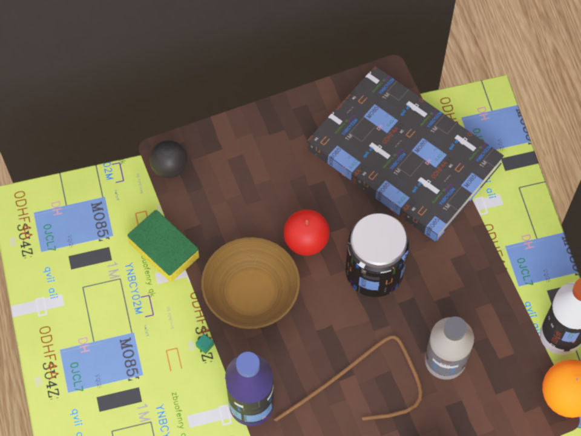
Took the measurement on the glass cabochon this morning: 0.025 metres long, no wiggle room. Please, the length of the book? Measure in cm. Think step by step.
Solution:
Distance from the camera ≈ 210.0 cm
Edge pixels: (339, 104), (470, 199)
Apparent size = √((470 - 339)² + (199 - 104)²) = 162 px
Focal length ≈ 1400 px
Real size = distance from the camera × apparent size / focal length = 210.0 × 162 / 1400 = 24.3 cm
